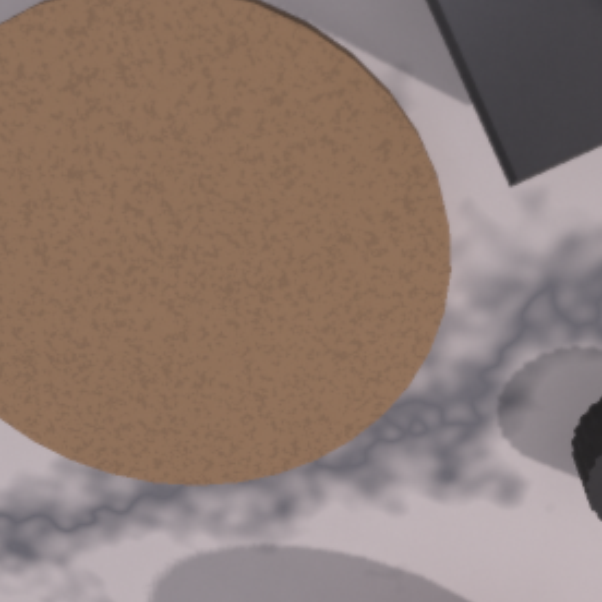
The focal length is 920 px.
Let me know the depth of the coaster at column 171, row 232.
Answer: ~16.7cm.
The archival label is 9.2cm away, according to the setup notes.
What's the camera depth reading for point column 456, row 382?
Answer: ~18.6cm.
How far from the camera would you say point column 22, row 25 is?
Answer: ~14.9cm.
